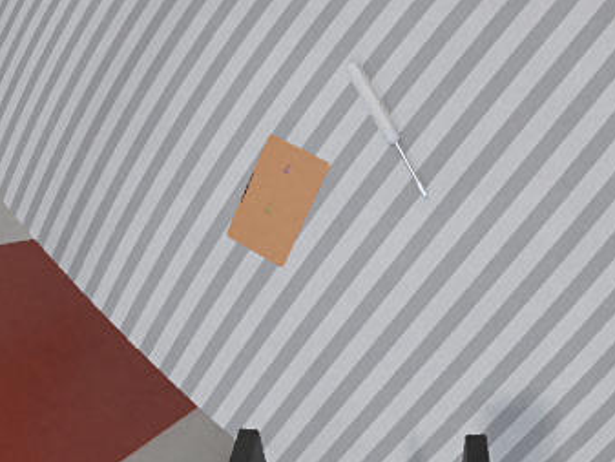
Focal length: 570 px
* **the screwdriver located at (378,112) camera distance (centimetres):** 38.4
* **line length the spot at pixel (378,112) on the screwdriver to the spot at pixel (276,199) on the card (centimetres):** 10.1
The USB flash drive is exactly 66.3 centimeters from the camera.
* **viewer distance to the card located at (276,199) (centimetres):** 42.6
